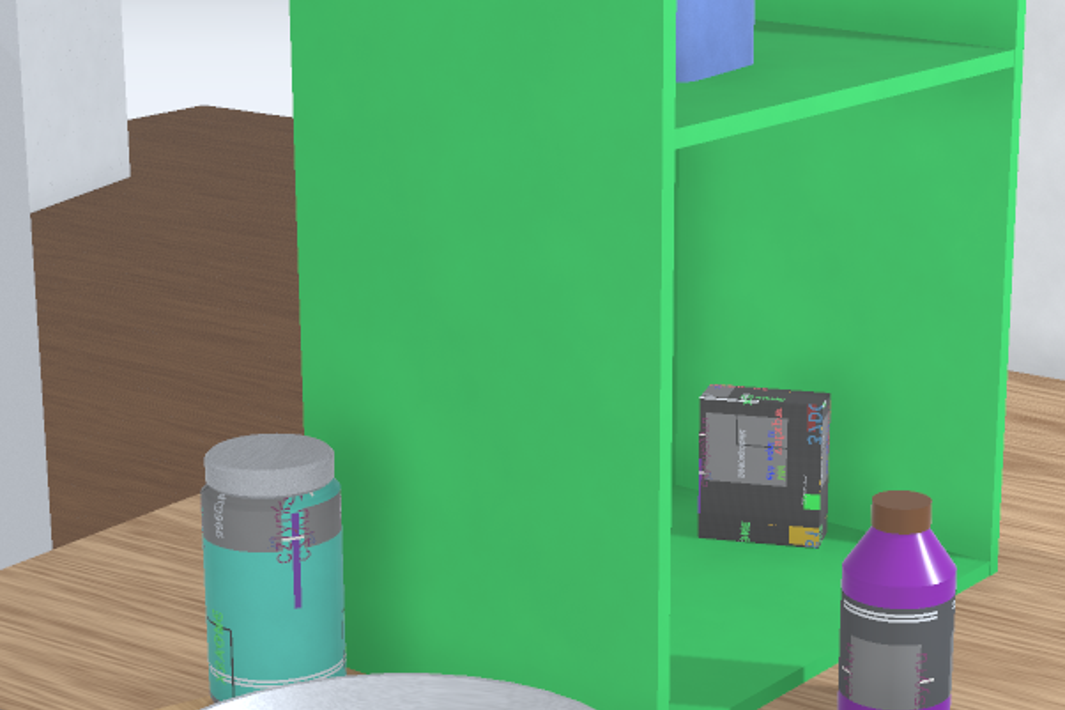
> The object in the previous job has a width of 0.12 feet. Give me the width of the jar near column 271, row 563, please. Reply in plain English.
Looks like 0.2 feet.
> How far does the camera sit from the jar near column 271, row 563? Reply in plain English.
Looks like 4 feet.
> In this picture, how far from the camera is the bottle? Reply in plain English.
Around 4 feet.
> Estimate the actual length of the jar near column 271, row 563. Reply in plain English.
It comes to about 0.4 feet.
